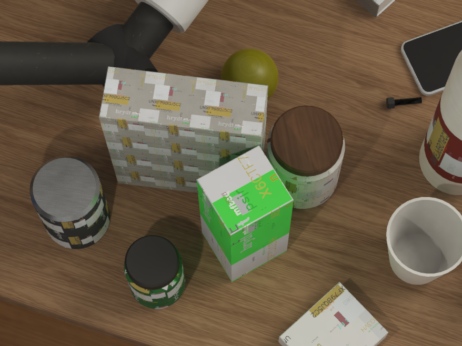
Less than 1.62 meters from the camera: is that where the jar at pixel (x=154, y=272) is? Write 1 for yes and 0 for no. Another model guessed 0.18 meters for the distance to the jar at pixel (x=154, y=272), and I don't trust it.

1

